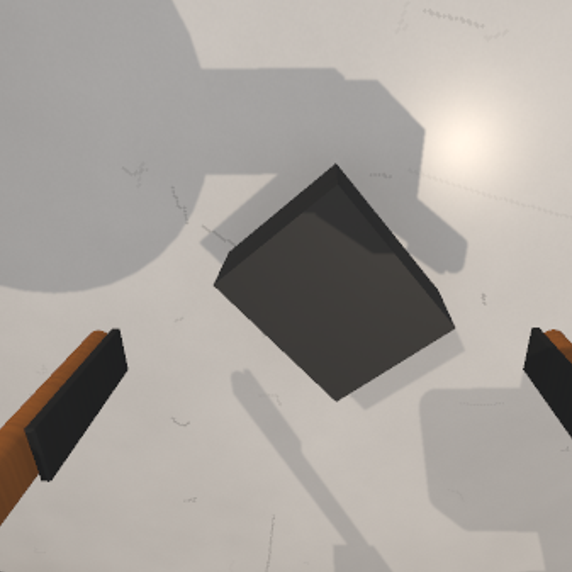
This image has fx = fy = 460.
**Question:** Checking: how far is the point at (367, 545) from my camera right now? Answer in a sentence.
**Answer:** Along the camera's viewing axis, the point at (367, 545) is 18 centimeters out.

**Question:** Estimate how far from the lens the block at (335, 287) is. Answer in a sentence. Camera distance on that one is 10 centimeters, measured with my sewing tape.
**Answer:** Along the camera's viewing axis, the block at (335, 287) is 10 centimeters out.

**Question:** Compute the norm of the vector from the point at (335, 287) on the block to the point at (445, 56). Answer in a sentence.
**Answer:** Taking depth into account, the point at (335, 287) on the block and the point at (445, 56) are 5.3 centimeters apart.

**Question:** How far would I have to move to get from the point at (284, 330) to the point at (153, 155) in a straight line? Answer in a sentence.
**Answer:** Measured point to point, the point at (284, 330) and the point at (153, 155) are 5.1 centimeters apart.

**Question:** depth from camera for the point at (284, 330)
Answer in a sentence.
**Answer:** The point at (284, 330) has a depth from the camera of 10.6 centimeters.

